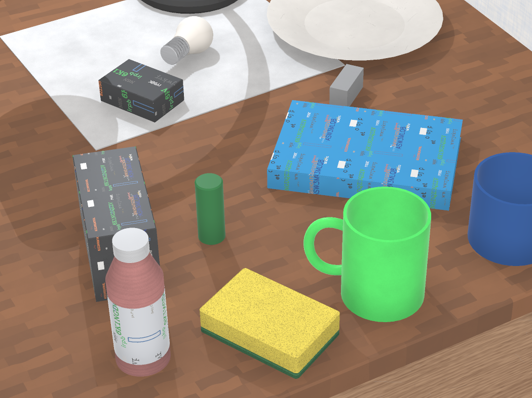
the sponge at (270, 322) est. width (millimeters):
74
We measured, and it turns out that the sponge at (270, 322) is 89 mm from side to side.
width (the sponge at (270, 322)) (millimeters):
89
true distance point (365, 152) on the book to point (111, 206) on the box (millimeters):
356
